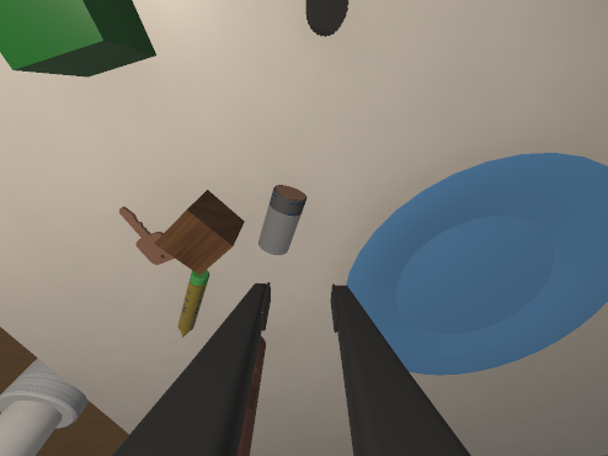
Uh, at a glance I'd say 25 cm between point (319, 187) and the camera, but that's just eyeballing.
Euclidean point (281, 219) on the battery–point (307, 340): 17.5 cm
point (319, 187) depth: 19.1 cm
